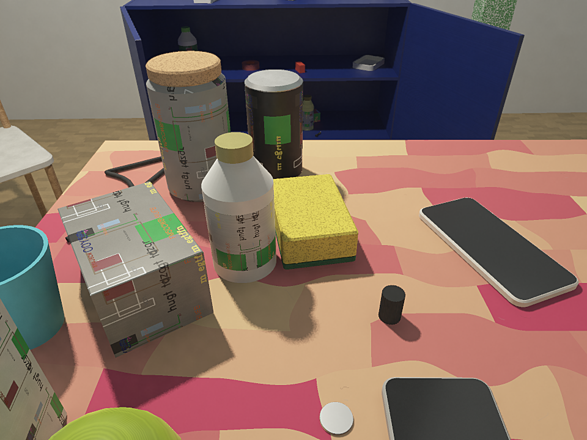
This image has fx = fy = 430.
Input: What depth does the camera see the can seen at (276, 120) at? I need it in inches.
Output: 19
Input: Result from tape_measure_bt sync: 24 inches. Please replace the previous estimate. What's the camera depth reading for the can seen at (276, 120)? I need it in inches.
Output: 24
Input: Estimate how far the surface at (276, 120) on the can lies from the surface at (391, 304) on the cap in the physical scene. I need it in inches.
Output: 12.2
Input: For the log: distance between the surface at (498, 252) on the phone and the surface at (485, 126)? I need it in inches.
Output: 43.5
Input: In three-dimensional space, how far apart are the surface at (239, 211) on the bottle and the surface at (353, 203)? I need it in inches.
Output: 9.3
